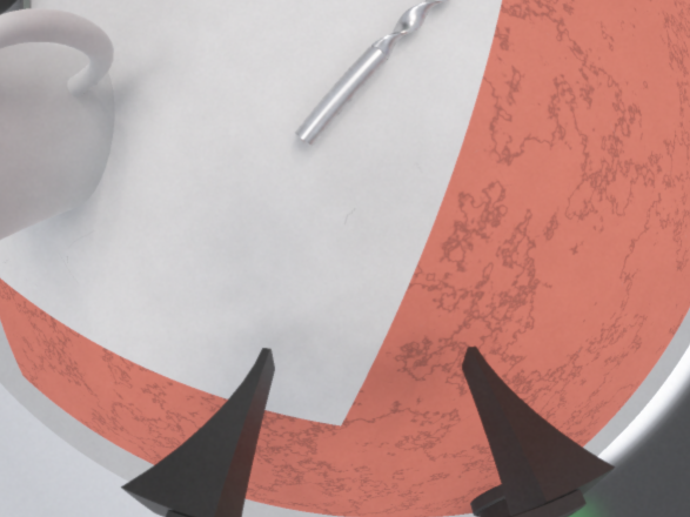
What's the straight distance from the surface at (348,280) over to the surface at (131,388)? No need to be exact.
Roughly 19 centimeters
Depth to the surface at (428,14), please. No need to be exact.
Roughly 8 centimeters
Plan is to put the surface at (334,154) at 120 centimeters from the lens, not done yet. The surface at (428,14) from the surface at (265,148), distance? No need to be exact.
Roughly 9 centimeters
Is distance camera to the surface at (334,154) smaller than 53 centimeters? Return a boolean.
True
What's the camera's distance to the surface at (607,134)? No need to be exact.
Roughly 10 centimeters
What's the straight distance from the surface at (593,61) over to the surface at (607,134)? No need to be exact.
Roughly 4 centimeters
